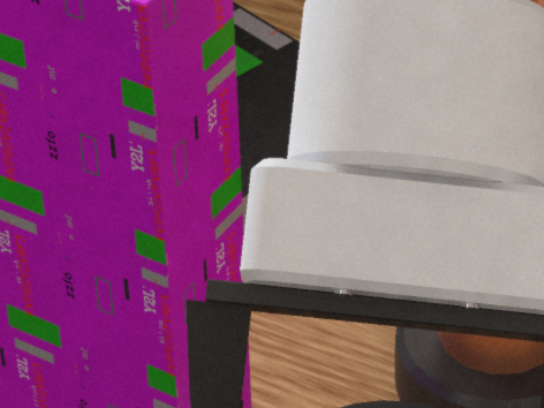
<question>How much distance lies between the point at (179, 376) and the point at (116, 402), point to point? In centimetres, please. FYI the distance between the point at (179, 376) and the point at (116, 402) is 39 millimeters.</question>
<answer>3.9 centimeters</answer>
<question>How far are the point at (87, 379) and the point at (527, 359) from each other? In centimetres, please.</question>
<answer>around 17.9 centimeters</answer>
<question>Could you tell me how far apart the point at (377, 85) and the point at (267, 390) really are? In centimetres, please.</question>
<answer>around 42.3 centimeters</answer>
